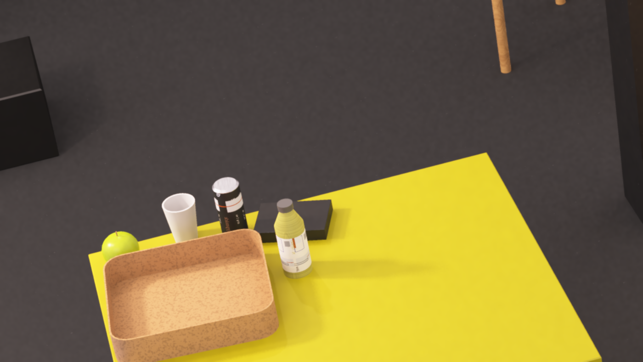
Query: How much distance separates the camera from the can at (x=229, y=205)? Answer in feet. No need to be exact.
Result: about 14 feet
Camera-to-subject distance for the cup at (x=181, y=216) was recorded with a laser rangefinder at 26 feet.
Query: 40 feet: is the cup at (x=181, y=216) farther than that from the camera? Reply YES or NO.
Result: NO
